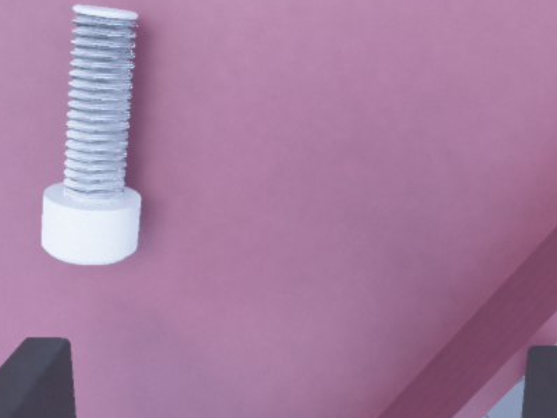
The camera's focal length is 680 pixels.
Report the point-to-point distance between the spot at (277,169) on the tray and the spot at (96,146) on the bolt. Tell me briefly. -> ~1.4 in
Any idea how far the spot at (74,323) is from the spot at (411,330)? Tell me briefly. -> Roughly 3 in.
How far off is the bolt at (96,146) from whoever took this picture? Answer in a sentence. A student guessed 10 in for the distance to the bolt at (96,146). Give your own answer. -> It's about 5 in away.
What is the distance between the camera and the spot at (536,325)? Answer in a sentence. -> The spot at (536,325) sits about 4.9 in away.
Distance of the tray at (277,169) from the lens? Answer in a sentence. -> The tray at (277,169) sits about 5.5 in away.
